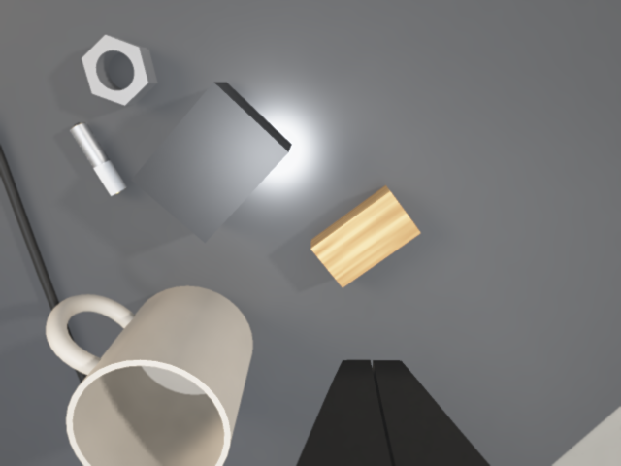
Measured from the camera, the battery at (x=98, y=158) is 28.9 cm away.
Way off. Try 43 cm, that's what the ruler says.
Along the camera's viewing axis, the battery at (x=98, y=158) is 43 cm out.
